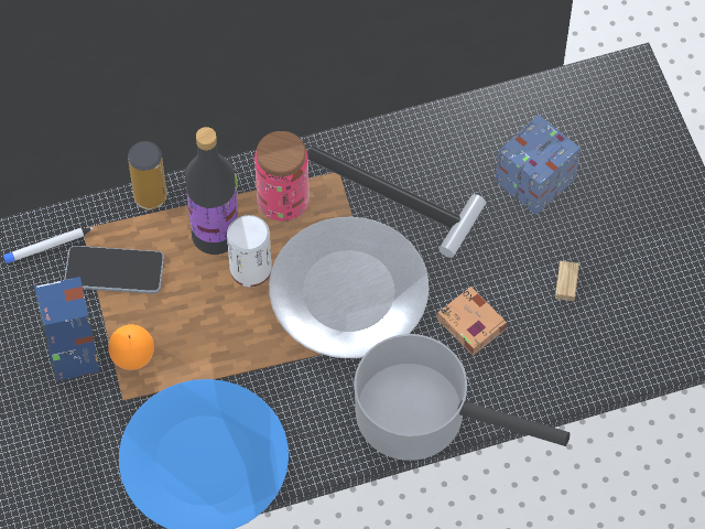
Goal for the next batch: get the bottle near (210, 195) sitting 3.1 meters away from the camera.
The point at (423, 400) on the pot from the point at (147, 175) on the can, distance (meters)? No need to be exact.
0.6 meters
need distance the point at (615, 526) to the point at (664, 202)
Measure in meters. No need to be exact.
0.9 meters
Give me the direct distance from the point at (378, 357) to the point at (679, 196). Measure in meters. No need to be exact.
0.6 meters
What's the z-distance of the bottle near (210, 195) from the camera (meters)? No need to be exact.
3.7 meters
